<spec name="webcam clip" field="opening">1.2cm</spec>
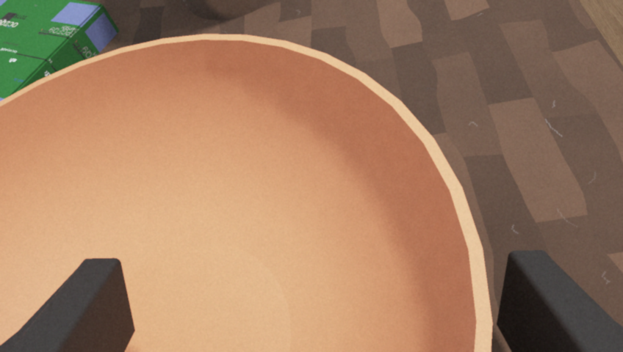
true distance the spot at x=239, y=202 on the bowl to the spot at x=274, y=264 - 3cm
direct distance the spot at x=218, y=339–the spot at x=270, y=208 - 5.1cm
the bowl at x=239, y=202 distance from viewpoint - 18.4cm
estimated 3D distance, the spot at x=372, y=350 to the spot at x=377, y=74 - 13.2cm
